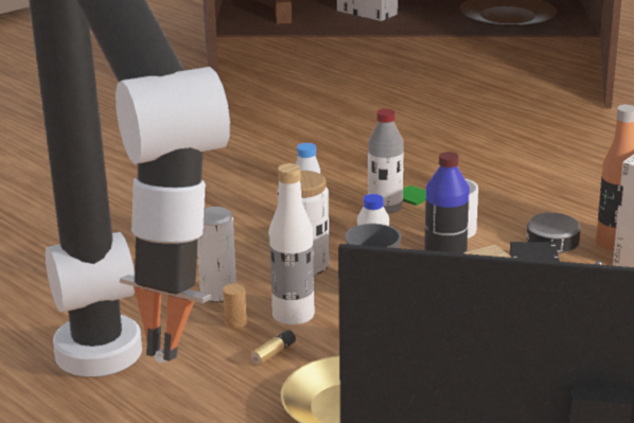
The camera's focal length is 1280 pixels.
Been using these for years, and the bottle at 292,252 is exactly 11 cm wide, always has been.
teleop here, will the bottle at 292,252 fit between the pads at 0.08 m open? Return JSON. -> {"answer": false}
